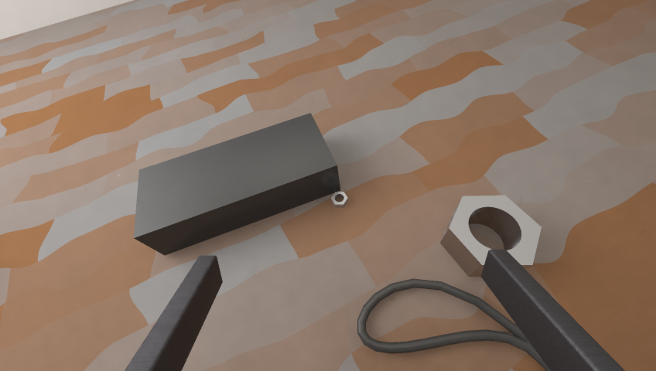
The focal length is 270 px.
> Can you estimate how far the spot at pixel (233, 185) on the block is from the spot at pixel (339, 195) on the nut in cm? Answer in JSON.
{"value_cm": 6.8}
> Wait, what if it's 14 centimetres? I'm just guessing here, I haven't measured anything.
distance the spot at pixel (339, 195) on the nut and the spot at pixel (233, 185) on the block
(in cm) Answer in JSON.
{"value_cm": 6.8}
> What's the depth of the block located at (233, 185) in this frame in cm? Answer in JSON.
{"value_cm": 16.1}
